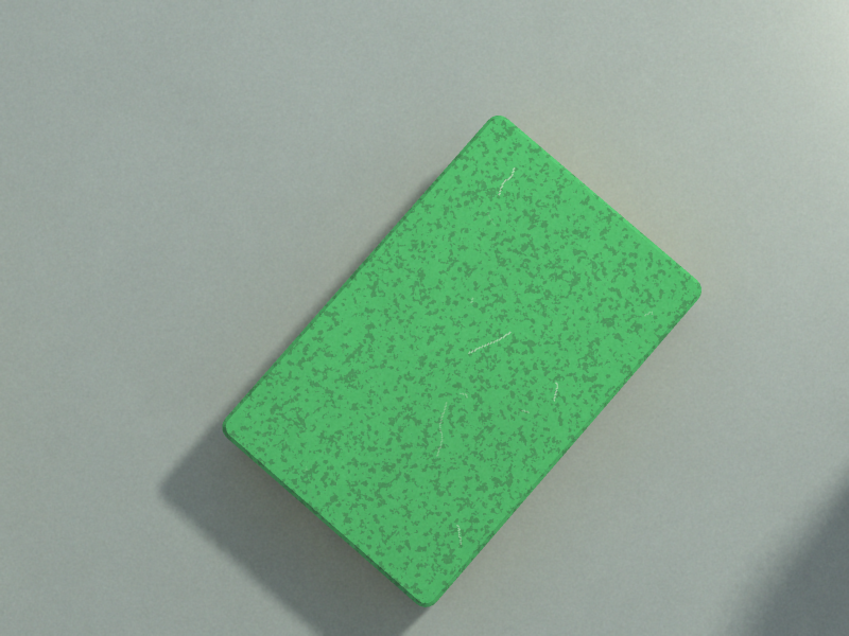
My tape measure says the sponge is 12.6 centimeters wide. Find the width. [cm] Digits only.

12.6

